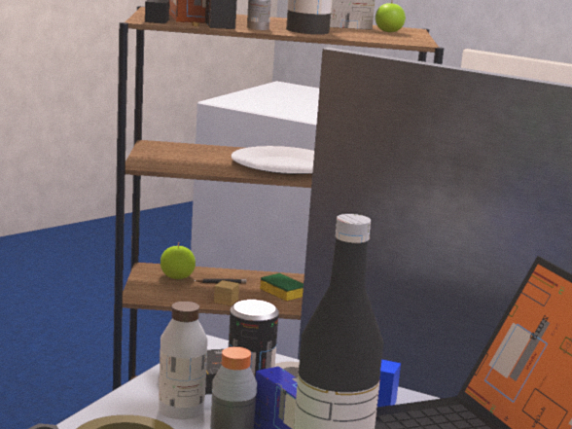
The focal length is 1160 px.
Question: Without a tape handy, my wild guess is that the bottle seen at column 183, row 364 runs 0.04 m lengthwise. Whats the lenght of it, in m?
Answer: The span of the bottle seen at column 183, row 364 along its longest direction is 0.13 m.

